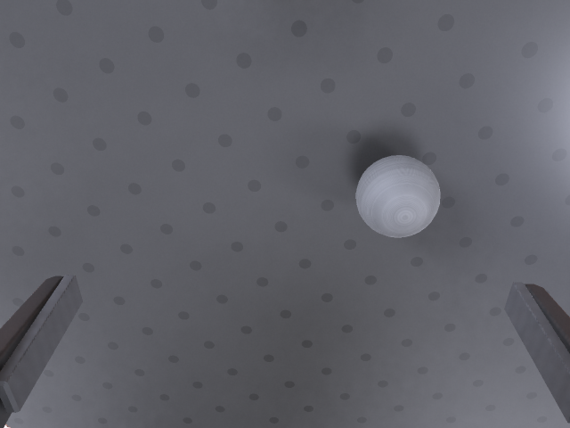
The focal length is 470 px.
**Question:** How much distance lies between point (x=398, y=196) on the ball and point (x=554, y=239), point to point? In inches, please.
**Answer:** 4.9

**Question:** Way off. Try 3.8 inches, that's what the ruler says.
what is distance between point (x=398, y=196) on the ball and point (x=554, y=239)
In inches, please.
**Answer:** 3.8

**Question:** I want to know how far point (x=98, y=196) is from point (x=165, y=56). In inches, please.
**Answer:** 2.9

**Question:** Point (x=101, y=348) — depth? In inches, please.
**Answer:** 10.4

